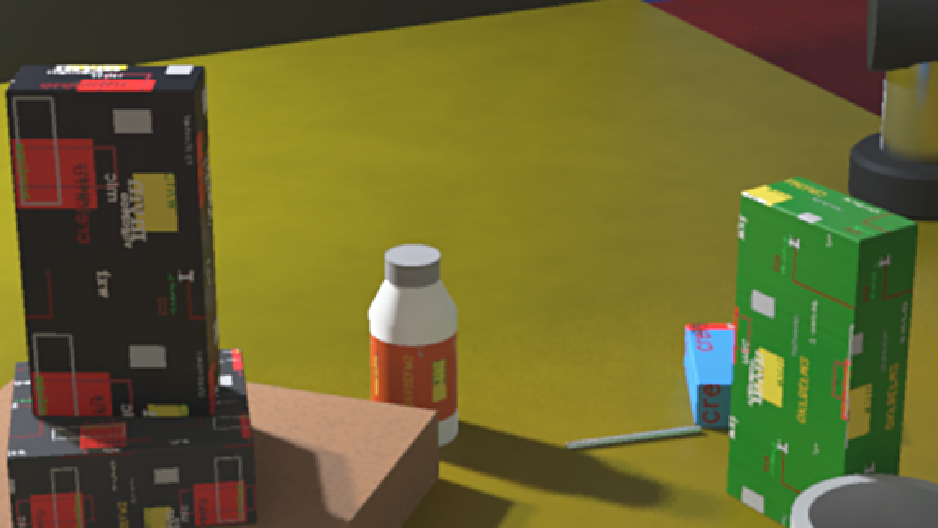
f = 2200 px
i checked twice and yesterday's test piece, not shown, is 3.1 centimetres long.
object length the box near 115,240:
17.1 centimetres
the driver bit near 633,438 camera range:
121.4 centimetres
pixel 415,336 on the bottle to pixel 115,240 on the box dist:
21.7 centimetres
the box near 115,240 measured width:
9.2 centimetres
